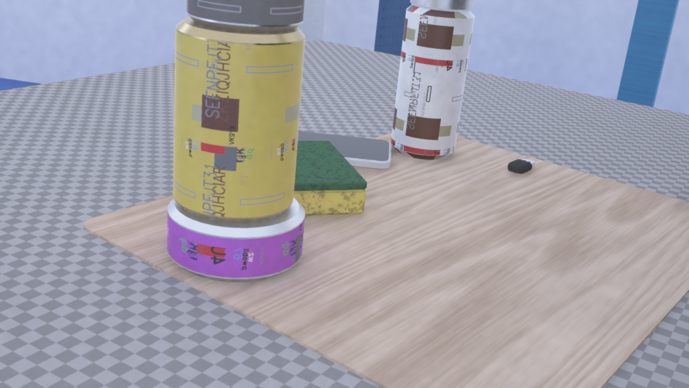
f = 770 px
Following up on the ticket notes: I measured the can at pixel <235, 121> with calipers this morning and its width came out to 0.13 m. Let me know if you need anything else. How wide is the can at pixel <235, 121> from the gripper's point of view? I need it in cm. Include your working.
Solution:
Physical span = 13.0 cm (your figure)
There's nothing to calculate: the width is 13.0 cm.
